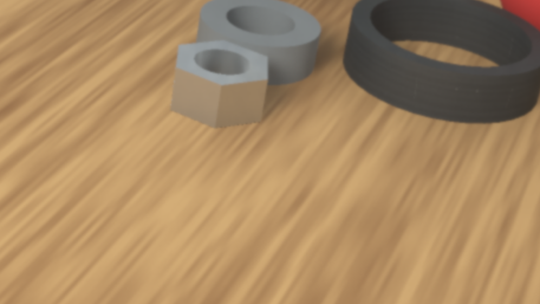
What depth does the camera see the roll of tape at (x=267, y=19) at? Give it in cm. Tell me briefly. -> Maybe 64.4 cm.
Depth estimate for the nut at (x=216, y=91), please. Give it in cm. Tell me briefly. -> 56.2 cm.
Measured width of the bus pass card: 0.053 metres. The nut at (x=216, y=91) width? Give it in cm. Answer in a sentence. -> I'd say 3.8 cm.
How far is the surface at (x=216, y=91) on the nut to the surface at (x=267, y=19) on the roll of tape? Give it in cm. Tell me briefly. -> About 9.2 cm, straight-line.
